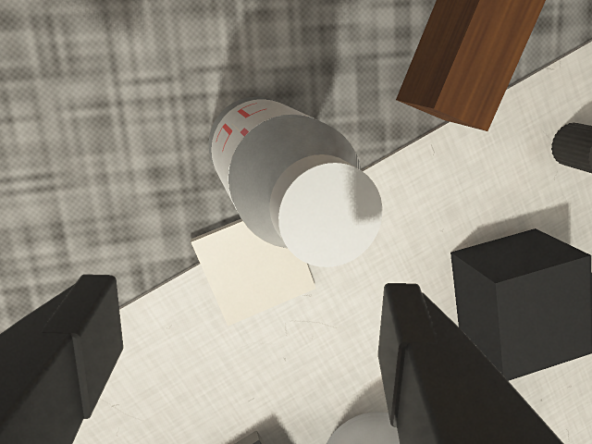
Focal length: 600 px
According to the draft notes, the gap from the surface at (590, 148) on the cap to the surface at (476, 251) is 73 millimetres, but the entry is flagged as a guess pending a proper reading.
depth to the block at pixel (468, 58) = 249 millimetres
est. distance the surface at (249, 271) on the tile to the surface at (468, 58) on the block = 139 millimetres
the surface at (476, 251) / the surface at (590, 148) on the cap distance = 75 millimetres
